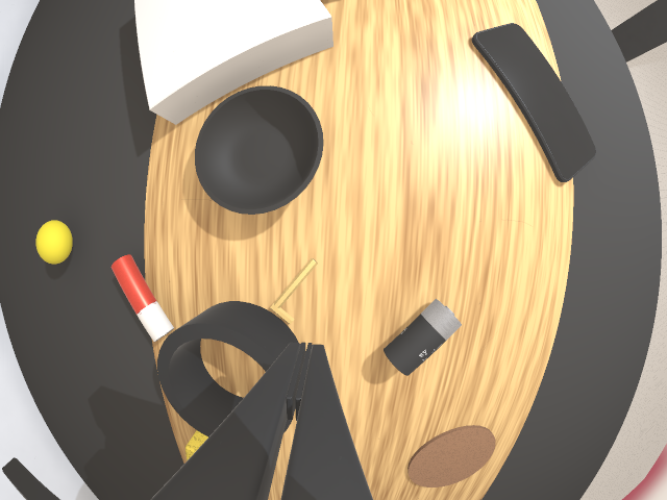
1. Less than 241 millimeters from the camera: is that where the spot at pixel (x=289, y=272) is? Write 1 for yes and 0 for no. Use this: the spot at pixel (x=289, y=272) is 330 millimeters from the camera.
0
